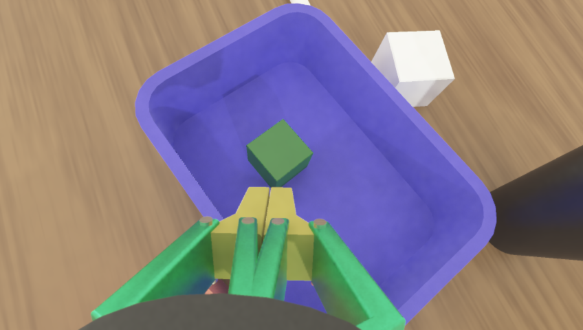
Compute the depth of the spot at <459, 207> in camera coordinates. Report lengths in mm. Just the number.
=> 218
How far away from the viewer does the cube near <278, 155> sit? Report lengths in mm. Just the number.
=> 220
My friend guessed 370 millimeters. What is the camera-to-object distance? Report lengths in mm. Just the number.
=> 220
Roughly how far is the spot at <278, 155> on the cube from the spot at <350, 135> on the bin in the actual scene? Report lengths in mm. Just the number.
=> 77
